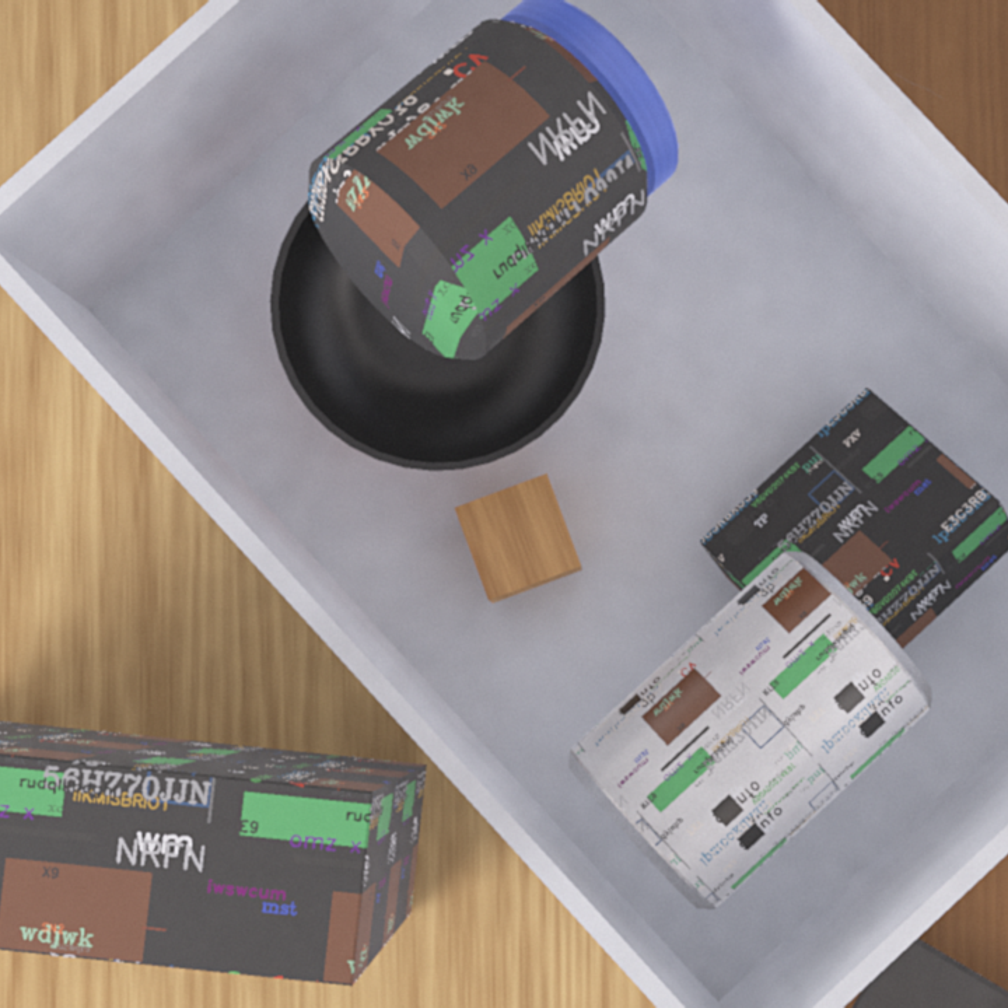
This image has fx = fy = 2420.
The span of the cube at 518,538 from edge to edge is 3.7 centimetres.
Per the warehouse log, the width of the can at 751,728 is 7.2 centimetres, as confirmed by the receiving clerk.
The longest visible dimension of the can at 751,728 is 10.9 centimetres.
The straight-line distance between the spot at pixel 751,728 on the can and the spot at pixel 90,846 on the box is 22 centimetres.
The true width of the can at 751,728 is 7.2 centimetres.
